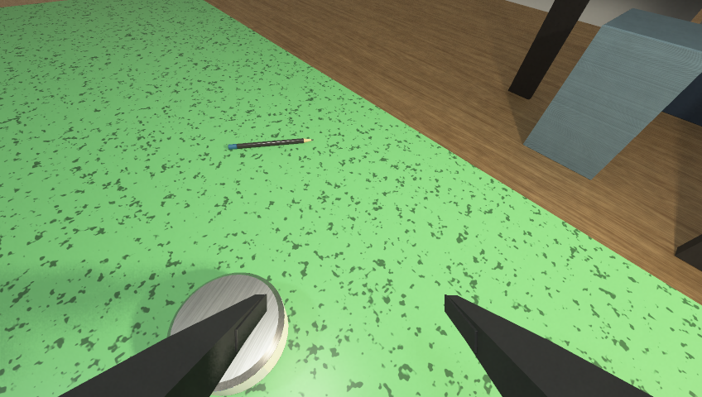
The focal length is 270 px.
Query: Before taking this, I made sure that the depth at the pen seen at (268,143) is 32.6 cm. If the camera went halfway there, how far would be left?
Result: 16.3 cm
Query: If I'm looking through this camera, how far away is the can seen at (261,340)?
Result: 16.6 cm
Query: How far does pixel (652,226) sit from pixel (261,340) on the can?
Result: 141.7 cm
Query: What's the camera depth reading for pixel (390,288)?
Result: 22.3 cm
